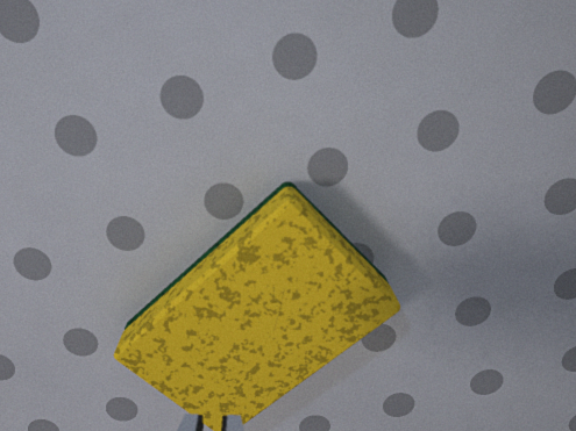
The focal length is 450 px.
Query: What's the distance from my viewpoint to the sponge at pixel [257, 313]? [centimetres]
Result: 19.7 centimeters from the camera.
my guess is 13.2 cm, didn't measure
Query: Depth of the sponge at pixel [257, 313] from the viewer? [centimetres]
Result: I'd estimate 19.7 centimeters.
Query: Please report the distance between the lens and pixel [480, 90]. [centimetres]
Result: Roughly 19.1 centimeters from the viewpoint.
